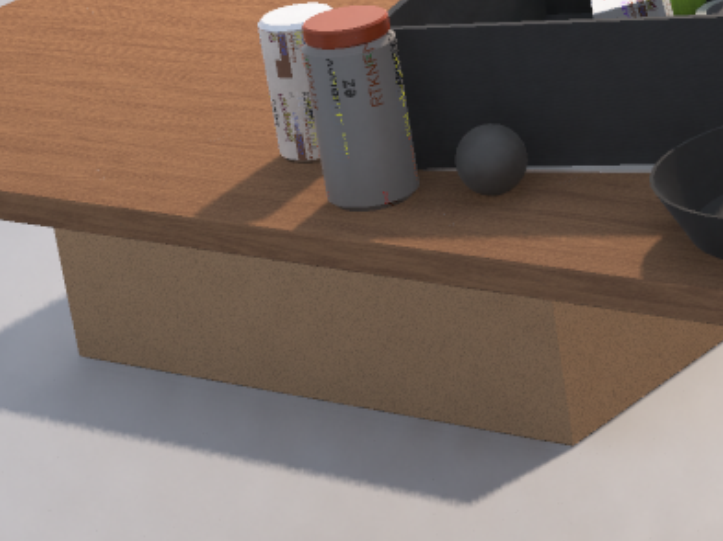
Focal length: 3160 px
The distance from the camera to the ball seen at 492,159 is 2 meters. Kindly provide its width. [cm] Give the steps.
Distance from the camera ≈ 200.0 cm (given)
Opposite edges: (457, 159), (527, 159)
Apparent size = 527 - 457 = 70 px
Actual size = distance from the camera * apparent size / focal length = 200.0 * 70 / 3160 = 4.4 cm
